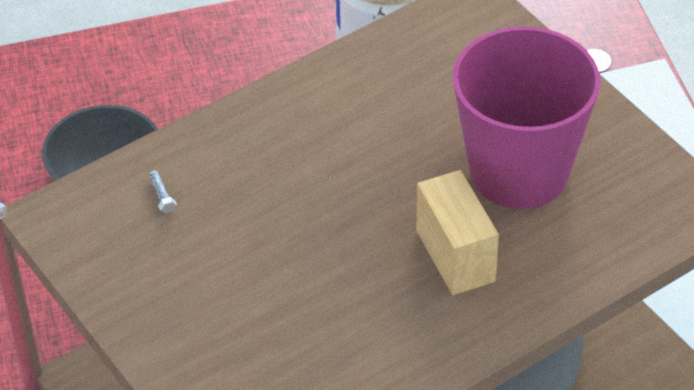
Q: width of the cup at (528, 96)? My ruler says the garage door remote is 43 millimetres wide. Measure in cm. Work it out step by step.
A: Distance ≈ 113.2 cm
Edge pixels: (455, 93), (582, 137)
Size in the image = √((582 - 455)² + (137 - 93)²) = 134 px
Focal length ≈ 1960 px
True size = distance · size in the image / focal length = 113.2 · 134 / 1960 = 7.7 cm
